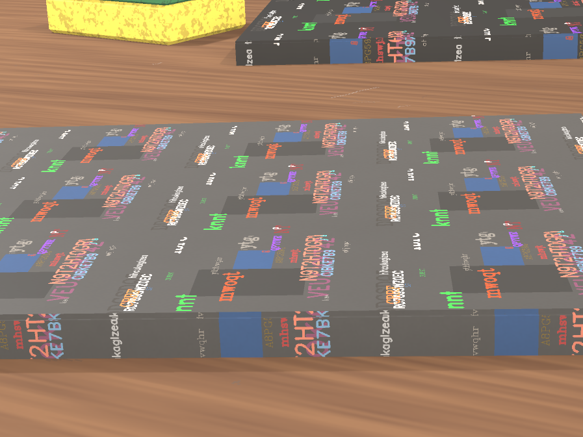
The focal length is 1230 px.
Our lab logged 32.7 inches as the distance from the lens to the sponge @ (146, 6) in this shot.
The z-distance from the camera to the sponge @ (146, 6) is 32.7 inches.
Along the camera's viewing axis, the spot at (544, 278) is 14 inches out.
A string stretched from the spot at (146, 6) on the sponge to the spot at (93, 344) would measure 20.4 inches.
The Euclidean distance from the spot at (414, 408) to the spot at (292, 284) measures 2.5 inches.
